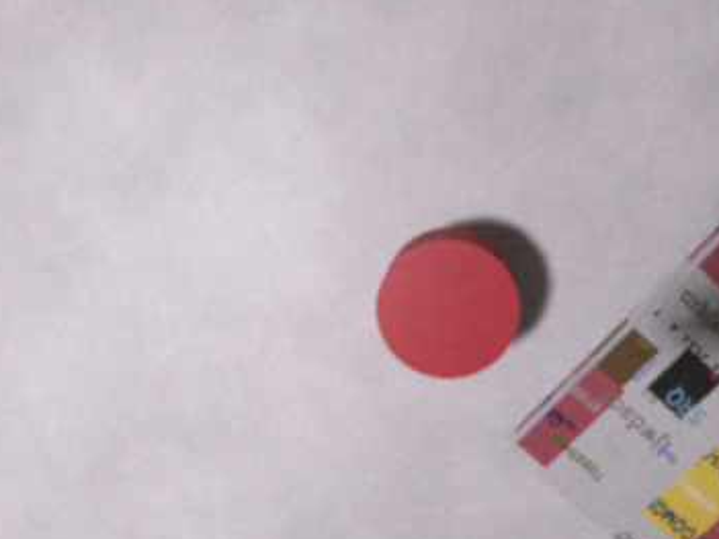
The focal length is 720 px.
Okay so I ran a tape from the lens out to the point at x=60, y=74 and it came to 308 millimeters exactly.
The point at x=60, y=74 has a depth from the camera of 308 millimeters.
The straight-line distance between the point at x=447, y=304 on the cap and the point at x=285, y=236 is 78 millimeters.
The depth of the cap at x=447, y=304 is 271 millimeters.
